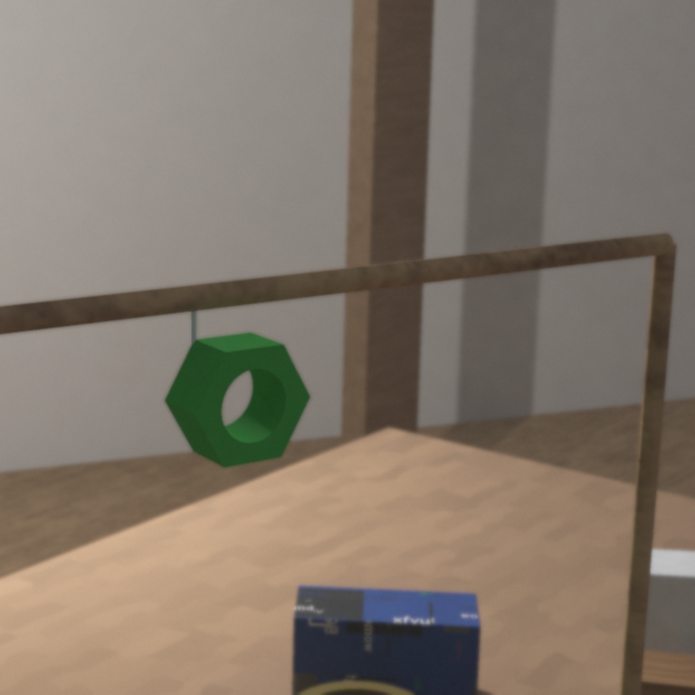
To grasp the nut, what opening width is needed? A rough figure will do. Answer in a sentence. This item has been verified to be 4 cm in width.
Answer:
No need to estimate: it's 4 cm.
